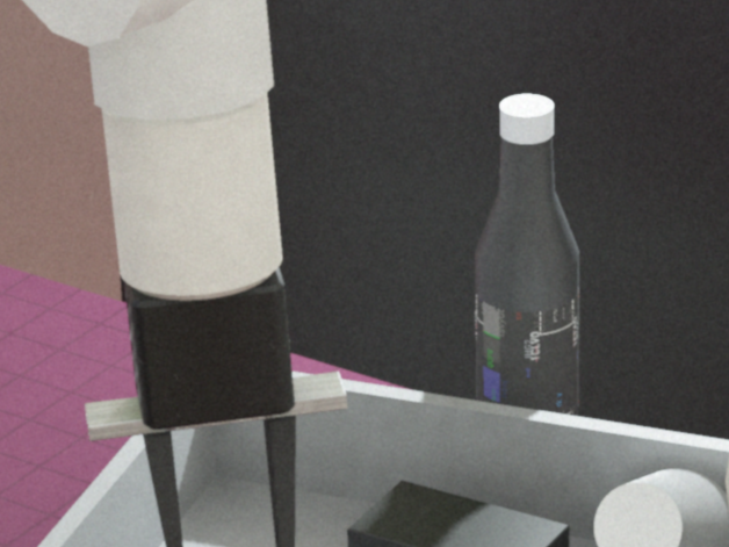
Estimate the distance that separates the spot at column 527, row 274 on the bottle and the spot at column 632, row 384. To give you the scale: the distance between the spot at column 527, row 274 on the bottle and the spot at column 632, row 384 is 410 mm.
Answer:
410 mm
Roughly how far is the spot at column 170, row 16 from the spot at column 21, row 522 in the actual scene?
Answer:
923 mm
